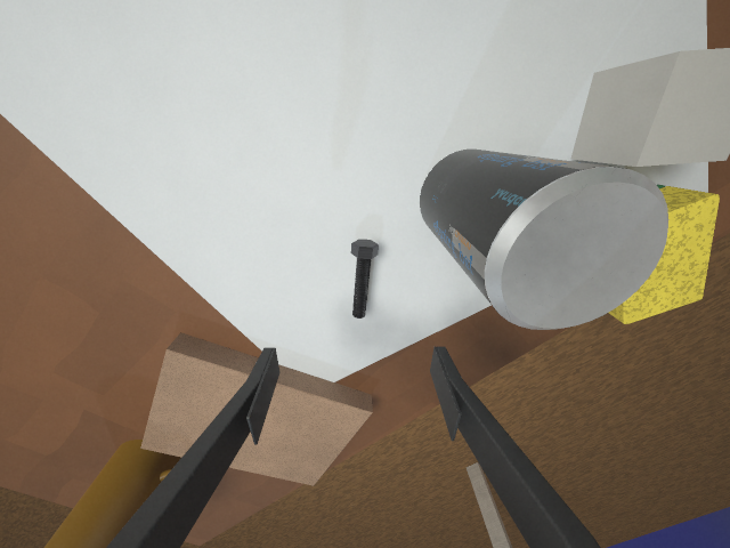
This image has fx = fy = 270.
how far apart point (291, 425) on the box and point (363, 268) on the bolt ~7.8 inches
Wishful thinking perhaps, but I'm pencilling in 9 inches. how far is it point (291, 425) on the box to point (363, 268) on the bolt Somewhere around 7.8 inches.
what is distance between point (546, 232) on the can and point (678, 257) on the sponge roughly 7.5 inches
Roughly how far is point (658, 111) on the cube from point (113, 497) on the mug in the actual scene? Approximately 21 inches.
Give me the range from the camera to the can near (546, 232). I'd say 3.6 inches.
